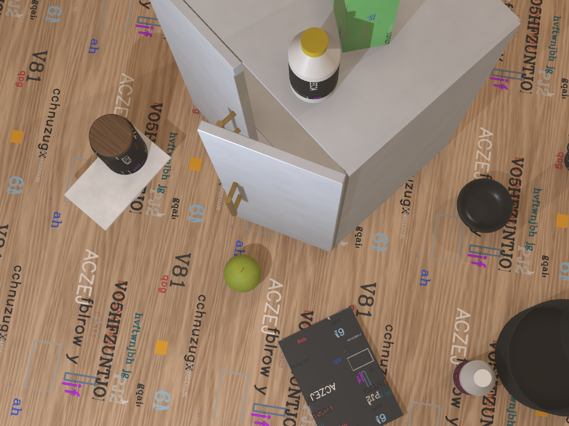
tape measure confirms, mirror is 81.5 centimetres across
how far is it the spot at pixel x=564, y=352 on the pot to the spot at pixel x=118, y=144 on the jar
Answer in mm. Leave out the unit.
889
